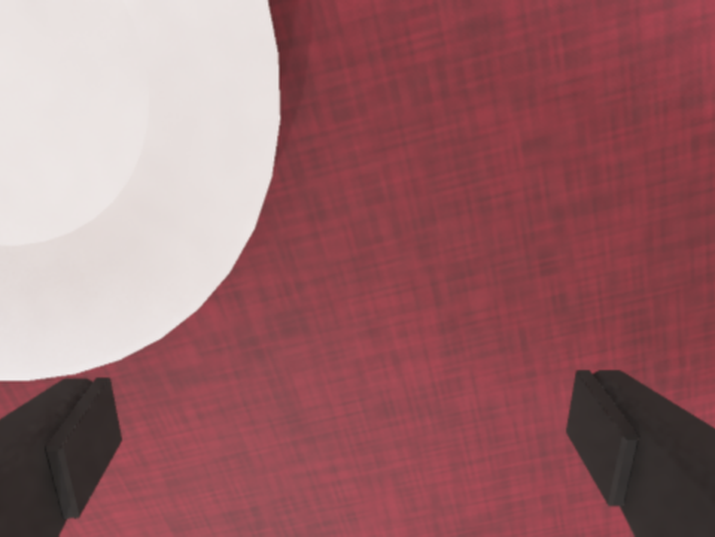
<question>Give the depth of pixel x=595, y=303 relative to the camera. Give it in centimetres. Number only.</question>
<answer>19.2</answer>
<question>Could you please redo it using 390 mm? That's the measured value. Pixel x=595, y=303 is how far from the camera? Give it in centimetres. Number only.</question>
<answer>39</answer>
